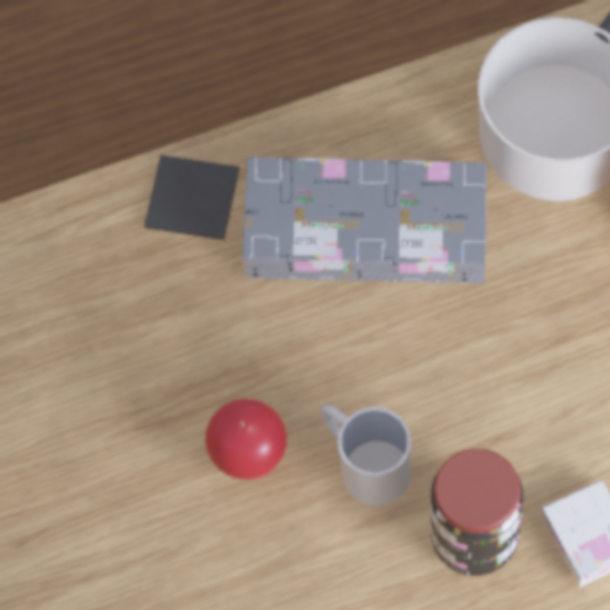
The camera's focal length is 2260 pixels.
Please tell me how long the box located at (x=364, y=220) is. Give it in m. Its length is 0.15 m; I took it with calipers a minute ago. 0.15
